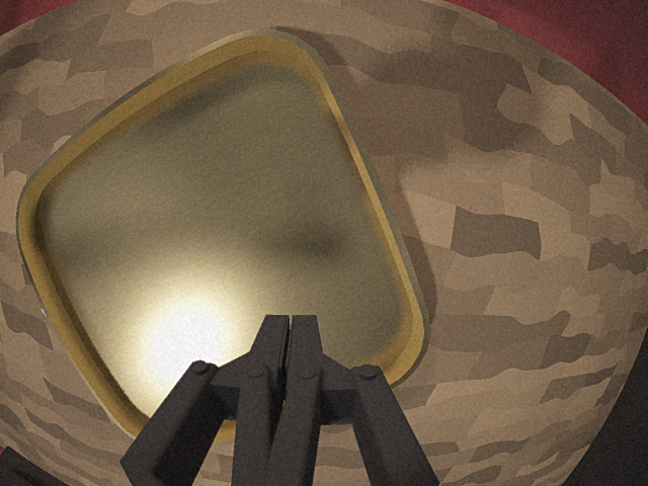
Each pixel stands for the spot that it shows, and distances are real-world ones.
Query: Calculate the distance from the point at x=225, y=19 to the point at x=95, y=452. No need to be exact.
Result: Approximately 47 cm
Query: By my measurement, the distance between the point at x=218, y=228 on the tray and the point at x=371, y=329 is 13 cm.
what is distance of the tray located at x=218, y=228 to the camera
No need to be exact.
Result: Approximately 19 cm
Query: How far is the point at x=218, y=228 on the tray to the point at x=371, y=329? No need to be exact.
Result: 13 cm
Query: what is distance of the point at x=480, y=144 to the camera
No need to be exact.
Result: Approximately 19 cm
